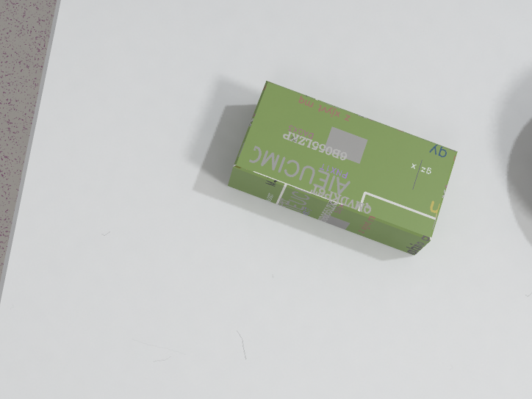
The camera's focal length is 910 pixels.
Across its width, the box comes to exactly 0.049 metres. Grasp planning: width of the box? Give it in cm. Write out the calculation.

Real span ≈ 4.9 cm (given)
No estimate is needed, so the answer is 4.9 cm.
